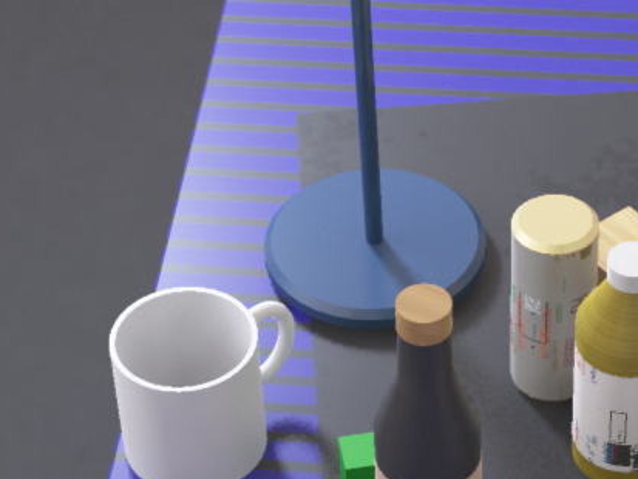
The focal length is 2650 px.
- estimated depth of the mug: 5.2 feet
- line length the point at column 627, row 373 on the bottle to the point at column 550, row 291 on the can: 0.3 feet
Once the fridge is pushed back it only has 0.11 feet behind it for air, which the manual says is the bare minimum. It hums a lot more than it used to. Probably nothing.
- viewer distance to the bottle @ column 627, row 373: 5.1 feet
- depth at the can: 5.2 feet
